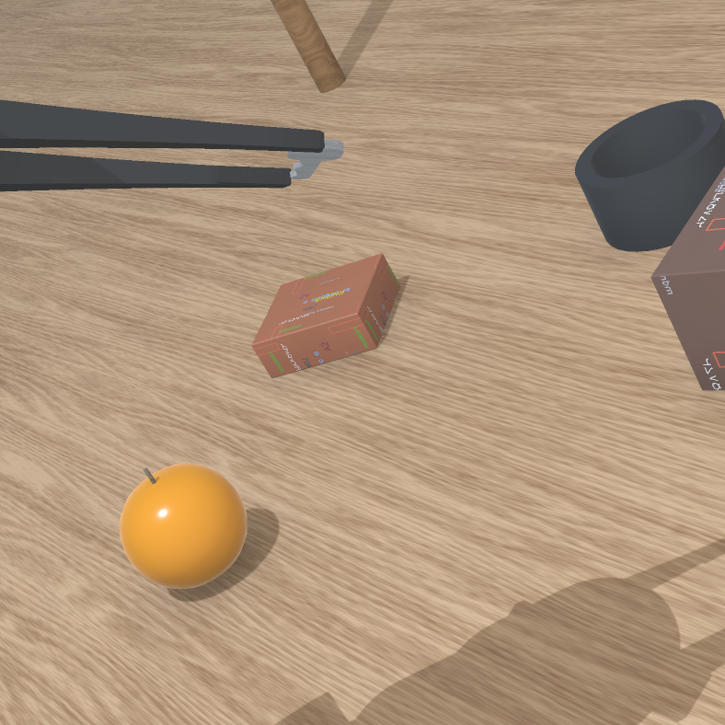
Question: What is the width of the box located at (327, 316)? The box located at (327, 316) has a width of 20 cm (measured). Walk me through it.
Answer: Actual span = 20.0 cm (as stated)
There's nothing to calculate: the width is 20.0 cm.
